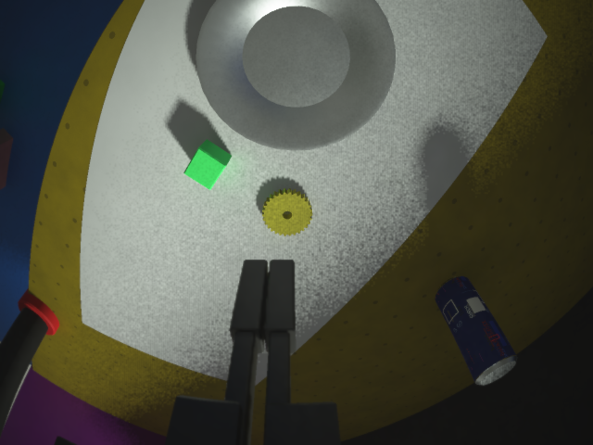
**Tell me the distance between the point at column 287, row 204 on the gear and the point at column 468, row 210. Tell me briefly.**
My estimate is 7.5 inches.

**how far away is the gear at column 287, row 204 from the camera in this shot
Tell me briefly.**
9.1 inches or so.

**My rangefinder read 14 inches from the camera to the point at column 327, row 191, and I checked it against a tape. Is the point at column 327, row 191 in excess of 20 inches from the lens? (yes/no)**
no

